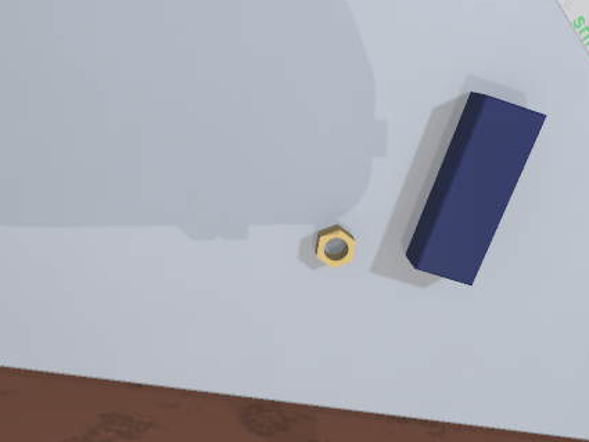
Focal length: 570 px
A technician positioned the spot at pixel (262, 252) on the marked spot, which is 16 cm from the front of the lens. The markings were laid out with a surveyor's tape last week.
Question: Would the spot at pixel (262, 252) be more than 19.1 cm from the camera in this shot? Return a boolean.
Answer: false

